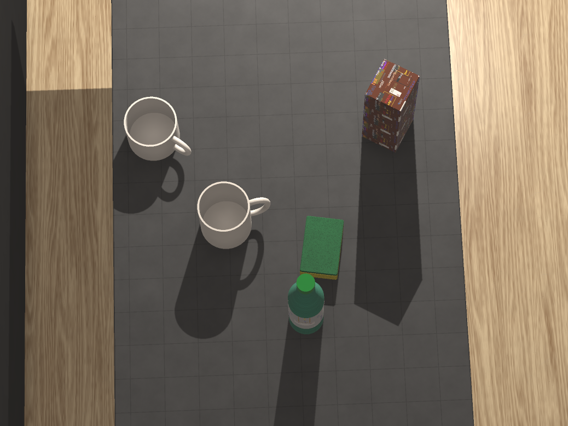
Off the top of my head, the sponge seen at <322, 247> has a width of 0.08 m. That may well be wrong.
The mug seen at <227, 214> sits 3.3 m from the camera.
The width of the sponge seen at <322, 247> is 0.06 m.
